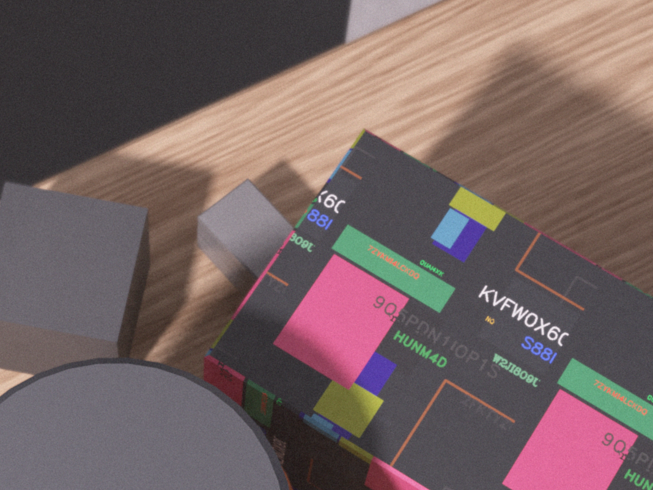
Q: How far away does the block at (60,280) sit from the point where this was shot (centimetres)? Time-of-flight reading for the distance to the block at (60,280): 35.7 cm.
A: 35.7
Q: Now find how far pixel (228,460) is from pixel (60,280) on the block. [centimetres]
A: 8.2
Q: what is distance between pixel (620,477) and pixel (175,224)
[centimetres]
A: 11.4
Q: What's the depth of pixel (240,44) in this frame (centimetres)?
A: 81.1
